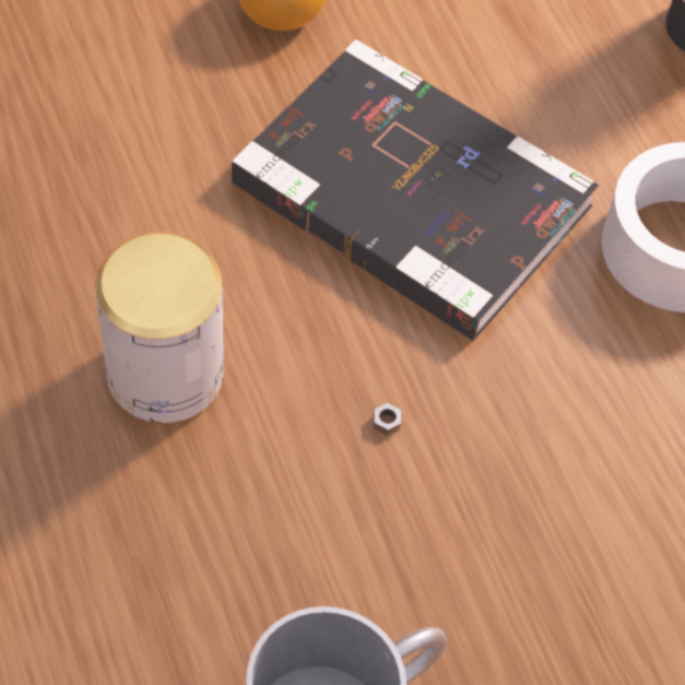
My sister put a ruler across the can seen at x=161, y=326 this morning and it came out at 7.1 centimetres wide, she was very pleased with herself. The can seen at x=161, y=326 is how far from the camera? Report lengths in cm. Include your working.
Actual size ~ 7.1 cm (your figure)
Edges: (101, 331), (222, 323)
Size in pixels = sqrt((222 - 101)**2 + (331 - 323)**2) = 121 px
Focal length ~ 1690 px
Depth = focal length * actual size / size in pixels = 1690 * 7.1 / 121 = 99.2 cm
